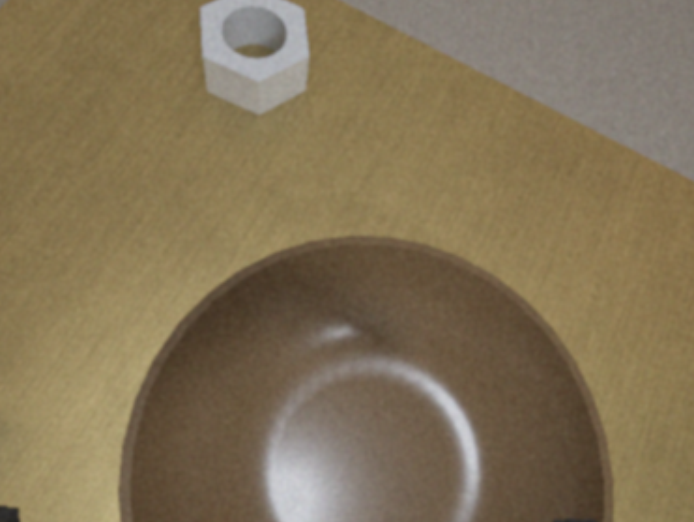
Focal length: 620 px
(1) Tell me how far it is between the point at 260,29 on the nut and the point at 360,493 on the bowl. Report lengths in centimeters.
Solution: 18 centimeters.
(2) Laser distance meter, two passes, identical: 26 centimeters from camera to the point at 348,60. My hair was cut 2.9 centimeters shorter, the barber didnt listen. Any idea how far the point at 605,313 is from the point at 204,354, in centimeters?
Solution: 14.7 centimeters.
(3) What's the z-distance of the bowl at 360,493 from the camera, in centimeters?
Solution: 19.2 centimeters.
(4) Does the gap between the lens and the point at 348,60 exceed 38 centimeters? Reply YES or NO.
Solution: NO.
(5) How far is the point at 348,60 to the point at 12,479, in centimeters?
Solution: 19.4 centimeters.
